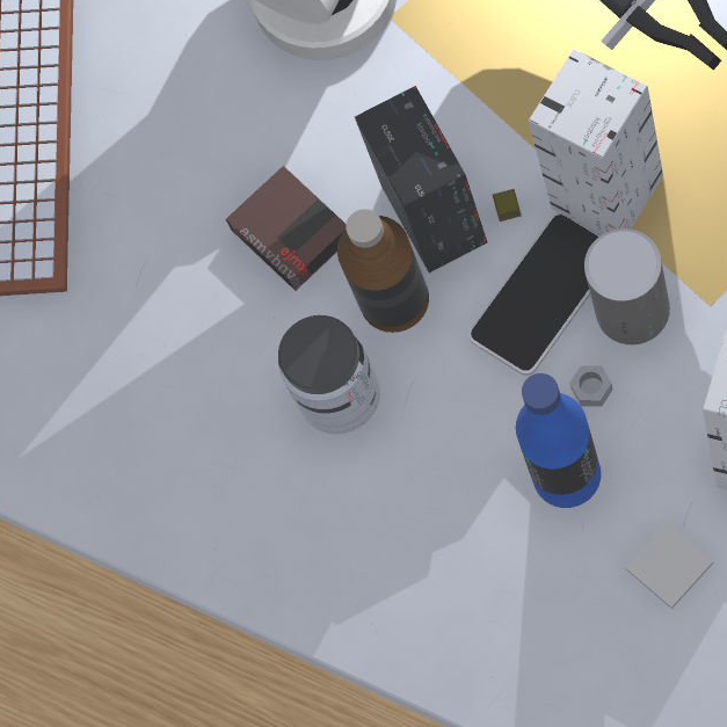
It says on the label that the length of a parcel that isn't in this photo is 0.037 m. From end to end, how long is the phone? 0.14 m
